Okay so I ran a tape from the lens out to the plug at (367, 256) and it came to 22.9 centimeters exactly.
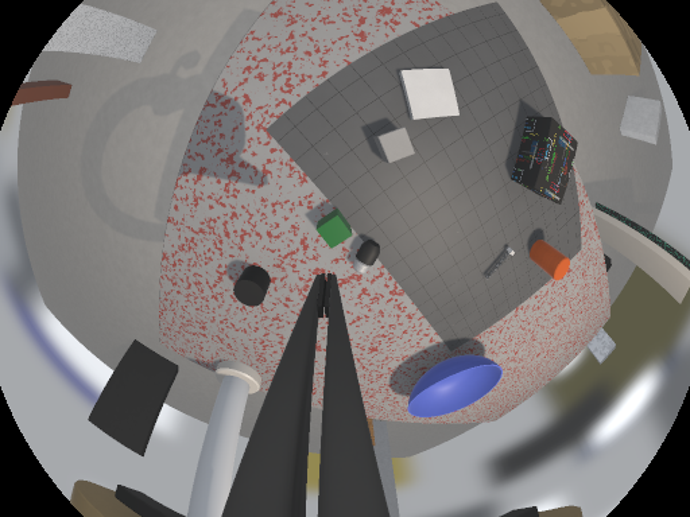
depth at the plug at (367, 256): 22.9 centimeters
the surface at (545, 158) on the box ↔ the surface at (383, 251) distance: 21.3 centimeters
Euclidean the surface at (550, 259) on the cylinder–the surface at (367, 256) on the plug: 25.1 centimeters
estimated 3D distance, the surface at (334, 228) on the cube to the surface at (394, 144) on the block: 9.2 centimeters
